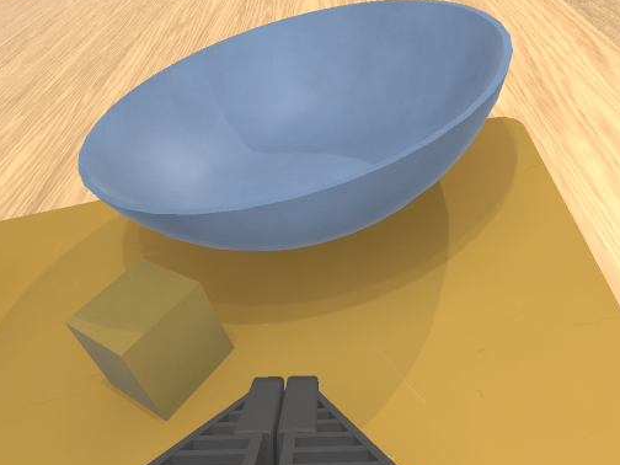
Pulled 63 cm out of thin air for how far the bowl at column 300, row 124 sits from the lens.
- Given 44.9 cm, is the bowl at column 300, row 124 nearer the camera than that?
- Yes.
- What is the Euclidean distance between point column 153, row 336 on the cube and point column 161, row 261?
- approx 8.7 cm
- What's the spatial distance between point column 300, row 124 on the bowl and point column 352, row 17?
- Around 6.3 cm.
